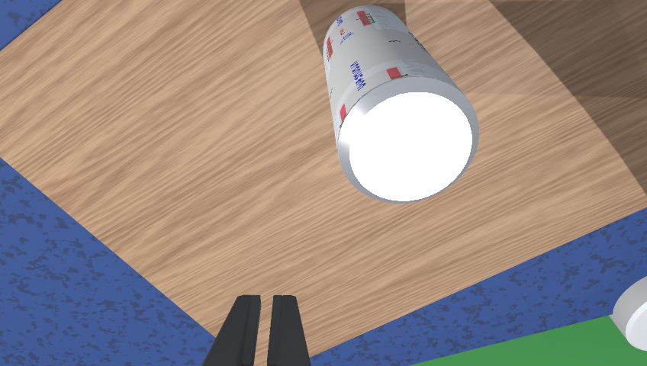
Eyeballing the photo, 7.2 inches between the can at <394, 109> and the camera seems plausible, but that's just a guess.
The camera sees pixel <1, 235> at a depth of 13.6 inches.
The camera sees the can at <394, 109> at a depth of 6.1 inches.
